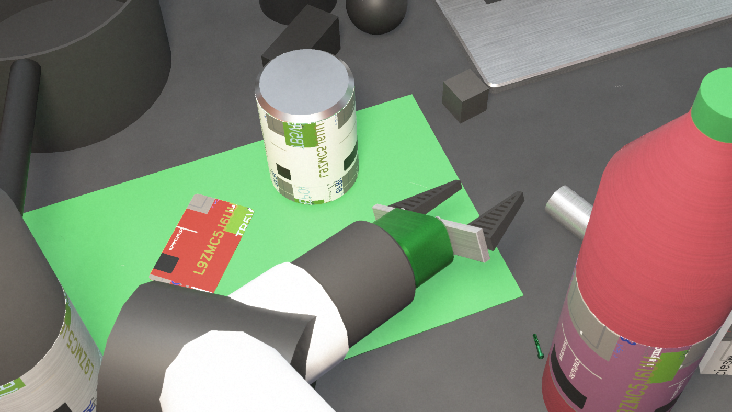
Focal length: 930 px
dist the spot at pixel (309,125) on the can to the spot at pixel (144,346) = 9 in
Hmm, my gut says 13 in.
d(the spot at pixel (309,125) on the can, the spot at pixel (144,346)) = 9 in
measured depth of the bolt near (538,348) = 26 in
